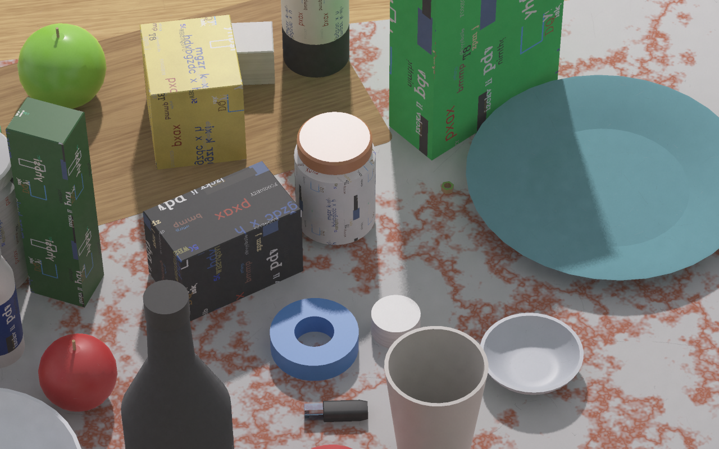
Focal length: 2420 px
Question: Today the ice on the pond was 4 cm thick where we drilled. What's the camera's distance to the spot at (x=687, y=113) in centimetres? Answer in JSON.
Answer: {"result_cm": 210}

